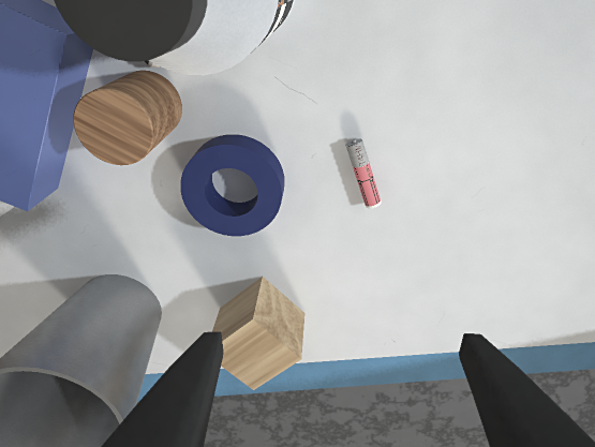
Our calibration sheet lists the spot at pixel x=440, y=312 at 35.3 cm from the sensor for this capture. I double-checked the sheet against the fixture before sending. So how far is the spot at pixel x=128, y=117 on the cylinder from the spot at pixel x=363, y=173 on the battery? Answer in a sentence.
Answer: The segment joining the spot at pixel x=128, y=117 on the cylinder and the spot at pixel x=363, y=173 on the battery has a length of 14.4 cm.
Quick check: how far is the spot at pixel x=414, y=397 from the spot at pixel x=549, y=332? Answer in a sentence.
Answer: A string stretched from the spot at pixel x=414, y=397 to the spot at pixel x=549, y=332 would measure 148.7 cm.
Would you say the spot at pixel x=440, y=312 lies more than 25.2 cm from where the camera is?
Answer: yes
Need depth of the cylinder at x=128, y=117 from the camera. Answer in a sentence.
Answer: The depth of the cylinder at x=128, y=117 is 23.4 cm.
